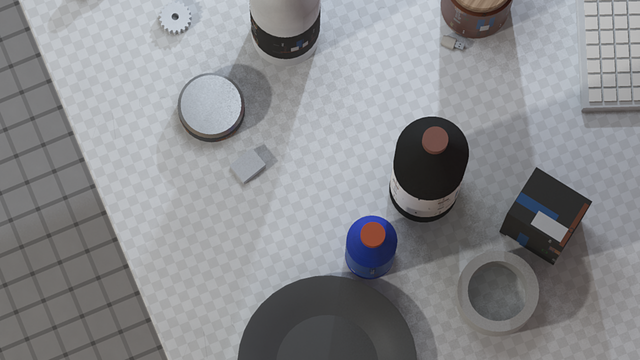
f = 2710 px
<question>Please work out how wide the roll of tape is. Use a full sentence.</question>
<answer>The roll of tape has a width of 10cm.</answer>
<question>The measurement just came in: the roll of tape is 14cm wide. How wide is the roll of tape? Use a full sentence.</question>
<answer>The true width of the roll of tape is 14cm.</answer>
